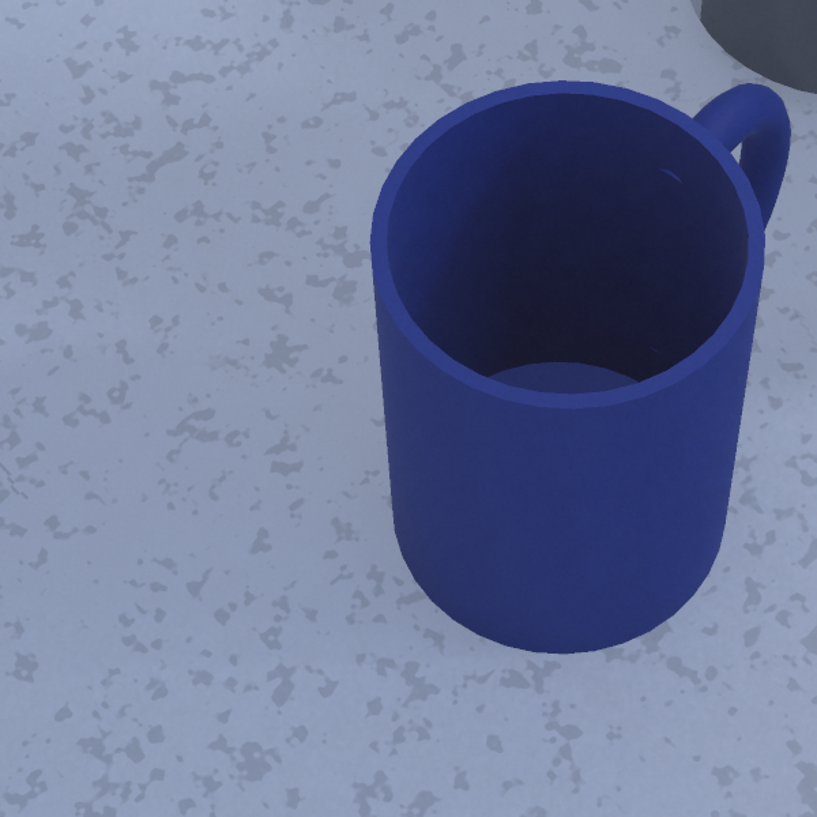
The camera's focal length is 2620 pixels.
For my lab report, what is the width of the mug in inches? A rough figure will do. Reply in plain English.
About 3 inches across.
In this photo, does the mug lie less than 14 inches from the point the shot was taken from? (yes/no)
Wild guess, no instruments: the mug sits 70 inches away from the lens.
no
